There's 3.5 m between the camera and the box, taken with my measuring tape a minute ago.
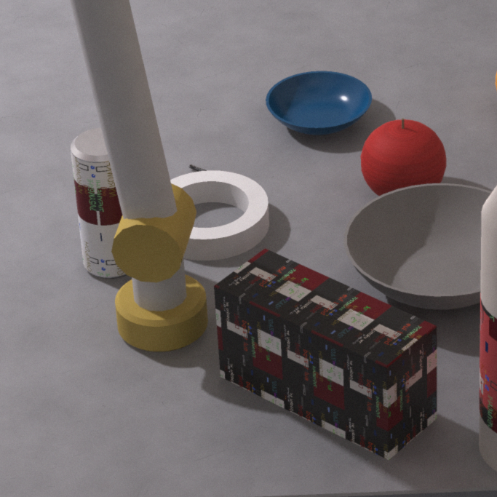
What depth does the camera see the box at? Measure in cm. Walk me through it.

Depth = 350.0 cm (as stated)
There's nothing to calculate: the depth is 350.0 cm.
